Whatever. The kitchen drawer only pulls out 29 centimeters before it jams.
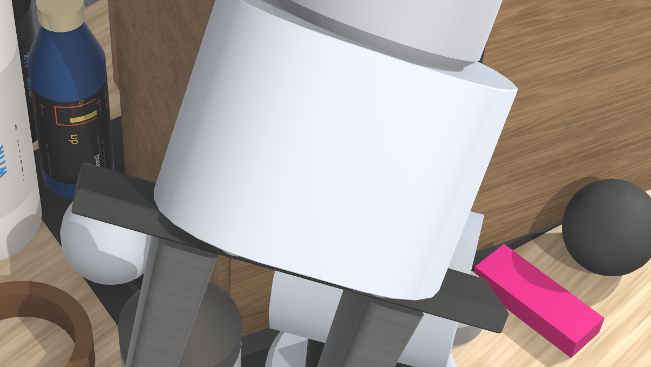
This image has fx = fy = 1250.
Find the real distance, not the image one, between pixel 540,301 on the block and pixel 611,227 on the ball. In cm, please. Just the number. 6.8
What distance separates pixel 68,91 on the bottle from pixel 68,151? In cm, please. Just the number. 5.4
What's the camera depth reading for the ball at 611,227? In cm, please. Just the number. 82.6
